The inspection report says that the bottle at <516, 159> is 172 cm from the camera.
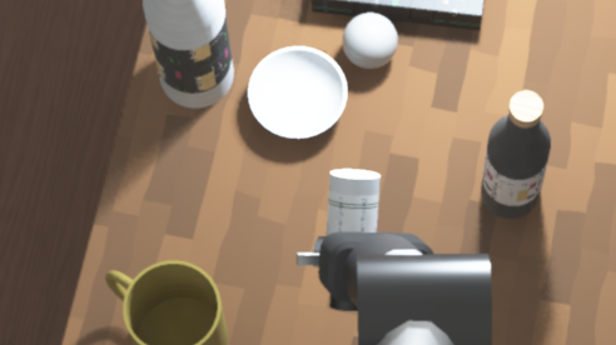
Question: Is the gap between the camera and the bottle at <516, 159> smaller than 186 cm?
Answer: yes

